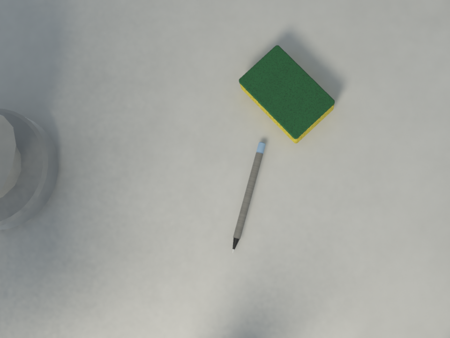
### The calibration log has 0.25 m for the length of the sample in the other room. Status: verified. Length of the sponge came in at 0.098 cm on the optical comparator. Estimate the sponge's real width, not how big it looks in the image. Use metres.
0.064 m.

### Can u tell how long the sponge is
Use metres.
0.098 cm can't be right. It looks like about 0.098 m.

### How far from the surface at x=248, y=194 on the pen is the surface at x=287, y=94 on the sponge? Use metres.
0.119 m.

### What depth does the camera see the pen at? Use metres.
0.636 m.

